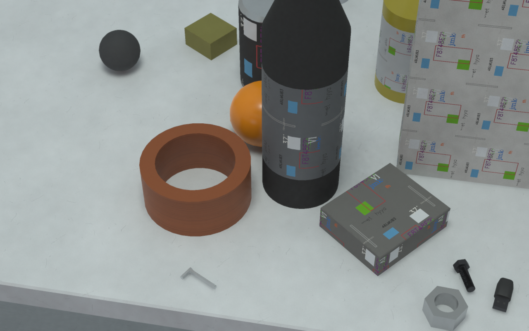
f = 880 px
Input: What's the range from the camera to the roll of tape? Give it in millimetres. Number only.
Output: 796
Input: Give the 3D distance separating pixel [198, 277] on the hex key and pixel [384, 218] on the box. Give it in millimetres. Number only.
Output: 177
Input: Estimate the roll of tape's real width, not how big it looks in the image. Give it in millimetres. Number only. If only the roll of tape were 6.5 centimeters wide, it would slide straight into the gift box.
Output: 101
